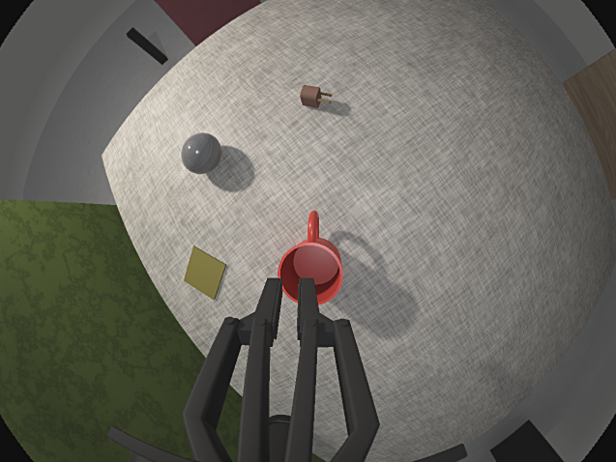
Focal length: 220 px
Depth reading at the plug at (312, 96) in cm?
28.1 centimetres.

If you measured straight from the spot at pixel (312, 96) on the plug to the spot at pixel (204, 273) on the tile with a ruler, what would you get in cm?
32.8 centimetres.

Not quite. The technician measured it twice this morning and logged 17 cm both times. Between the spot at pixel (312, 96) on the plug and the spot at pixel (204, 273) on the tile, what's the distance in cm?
17 centimetres.

